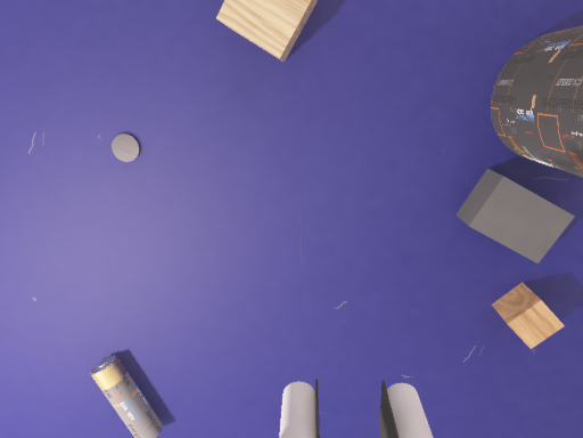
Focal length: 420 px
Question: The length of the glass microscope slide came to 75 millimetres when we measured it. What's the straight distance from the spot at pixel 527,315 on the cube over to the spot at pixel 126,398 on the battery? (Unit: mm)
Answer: 286 millimetres

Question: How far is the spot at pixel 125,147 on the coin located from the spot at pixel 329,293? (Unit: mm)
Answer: 169 millimetres

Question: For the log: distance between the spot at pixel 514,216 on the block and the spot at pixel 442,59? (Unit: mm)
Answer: 103 millimetres

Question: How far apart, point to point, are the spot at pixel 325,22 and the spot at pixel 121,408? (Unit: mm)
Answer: 302 millimetres

